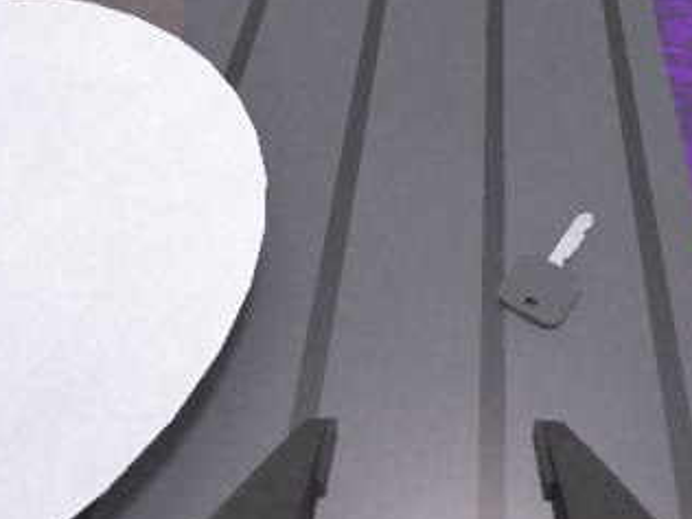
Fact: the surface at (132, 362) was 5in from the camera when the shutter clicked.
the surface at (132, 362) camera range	5in.
